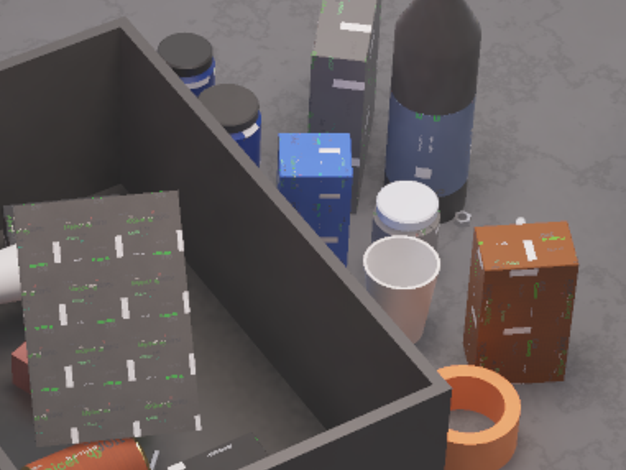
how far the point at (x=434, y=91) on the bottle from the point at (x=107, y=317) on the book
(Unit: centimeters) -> 44
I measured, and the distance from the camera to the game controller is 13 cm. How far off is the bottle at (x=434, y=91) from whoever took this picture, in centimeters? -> 335
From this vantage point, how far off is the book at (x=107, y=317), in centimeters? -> 314
